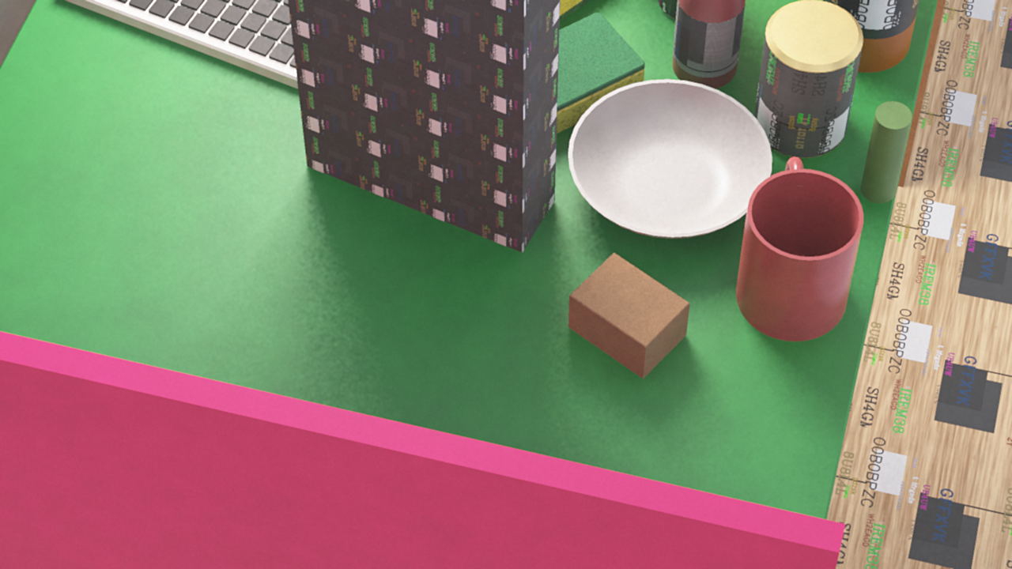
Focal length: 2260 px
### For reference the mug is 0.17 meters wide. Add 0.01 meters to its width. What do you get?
0.18 meters

